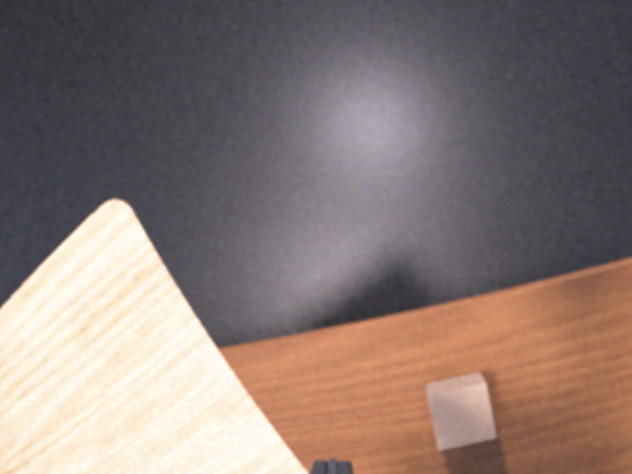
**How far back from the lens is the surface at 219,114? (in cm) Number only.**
112

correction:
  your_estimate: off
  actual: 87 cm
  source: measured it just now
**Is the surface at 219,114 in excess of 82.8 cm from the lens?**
Yep.

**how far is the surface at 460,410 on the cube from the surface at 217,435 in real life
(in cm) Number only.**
10.8

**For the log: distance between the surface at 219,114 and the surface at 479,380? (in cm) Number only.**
78.3

